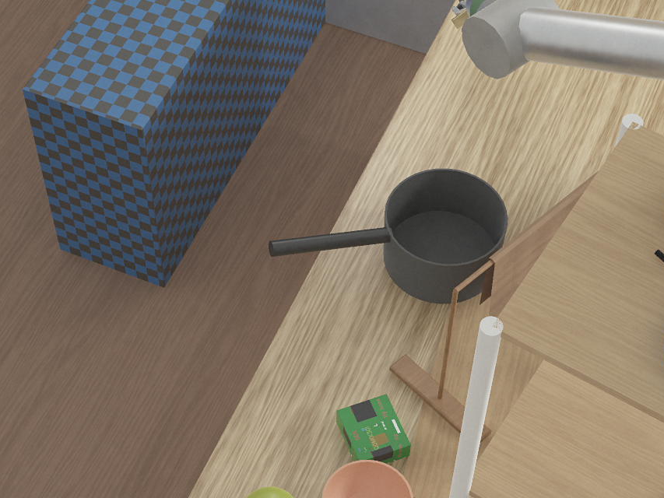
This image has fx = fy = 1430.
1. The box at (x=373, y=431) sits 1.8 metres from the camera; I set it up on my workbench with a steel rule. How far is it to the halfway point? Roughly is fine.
0.9 metres.
